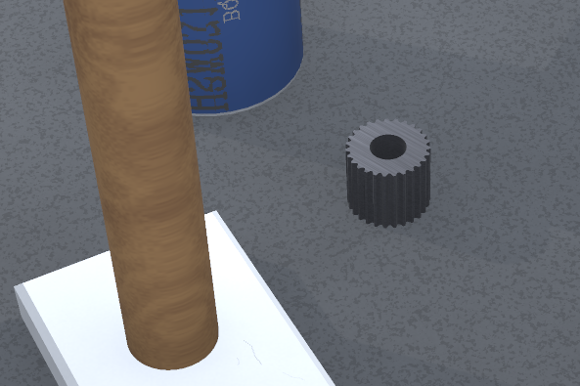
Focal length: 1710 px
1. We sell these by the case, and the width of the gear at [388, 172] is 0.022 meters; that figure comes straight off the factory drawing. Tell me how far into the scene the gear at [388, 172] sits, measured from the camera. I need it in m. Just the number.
0.446
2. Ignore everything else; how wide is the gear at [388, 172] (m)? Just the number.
0.022
